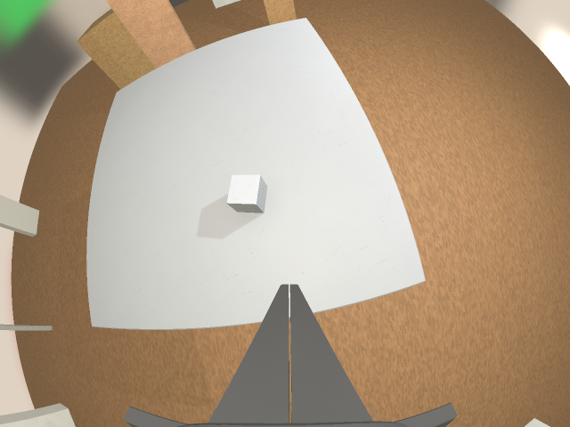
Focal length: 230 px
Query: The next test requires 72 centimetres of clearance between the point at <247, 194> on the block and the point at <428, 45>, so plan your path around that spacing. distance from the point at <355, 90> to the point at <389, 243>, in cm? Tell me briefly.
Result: ~139.4 centimetres
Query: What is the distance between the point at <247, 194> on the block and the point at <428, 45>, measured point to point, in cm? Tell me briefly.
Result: About 230.2 centimetres, straight-line.
